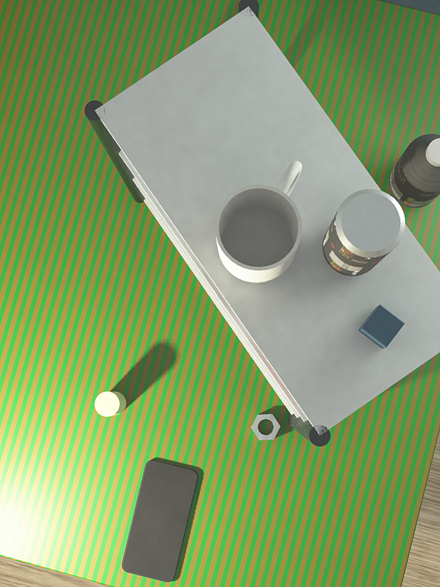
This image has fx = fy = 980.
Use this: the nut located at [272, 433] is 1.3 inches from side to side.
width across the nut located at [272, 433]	1.3 inches.
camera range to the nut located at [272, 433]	50.7 inches.
